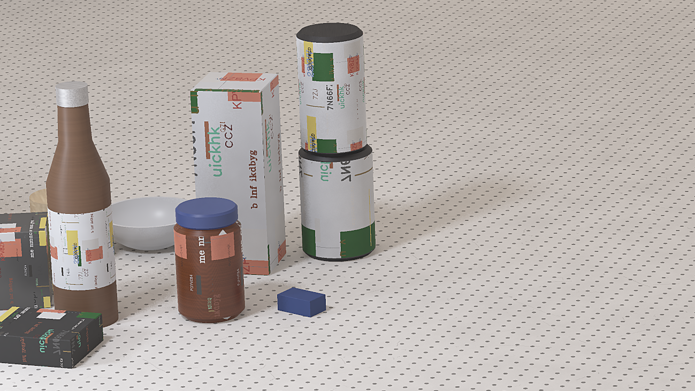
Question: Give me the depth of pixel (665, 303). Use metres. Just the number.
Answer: 2.74

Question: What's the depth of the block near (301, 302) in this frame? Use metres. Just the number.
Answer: 2.74

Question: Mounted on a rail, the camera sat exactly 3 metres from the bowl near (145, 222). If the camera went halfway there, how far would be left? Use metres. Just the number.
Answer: 1.5

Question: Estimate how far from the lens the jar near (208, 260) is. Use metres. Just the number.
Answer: 2.7

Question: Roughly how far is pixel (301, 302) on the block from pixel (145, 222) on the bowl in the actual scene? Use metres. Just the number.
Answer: 0.32

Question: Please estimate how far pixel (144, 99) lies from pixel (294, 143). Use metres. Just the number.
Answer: 0.28

